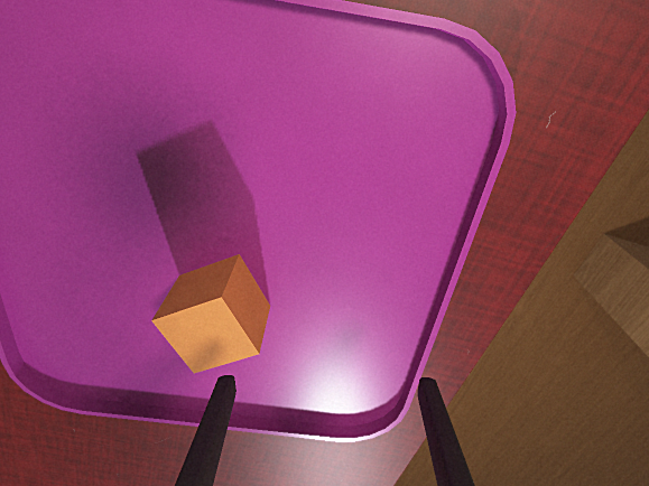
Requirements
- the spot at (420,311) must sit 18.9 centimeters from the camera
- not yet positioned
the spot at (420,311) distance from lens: 23.8 centimeters
